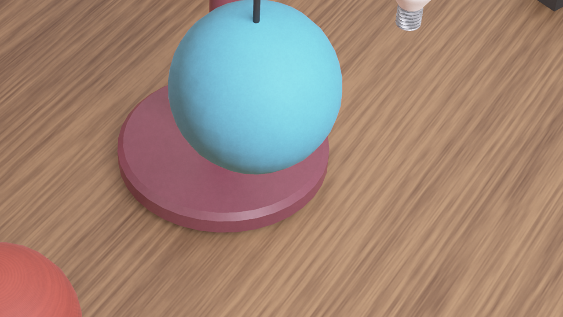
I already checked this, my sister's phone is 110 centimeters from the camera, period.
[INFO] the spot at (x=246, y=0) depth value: 49 centimeters.
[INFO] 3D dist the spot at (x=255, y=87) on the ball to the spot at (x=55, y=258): 20 centimeters.
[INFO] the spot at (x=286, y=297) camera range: 62 centimeters.
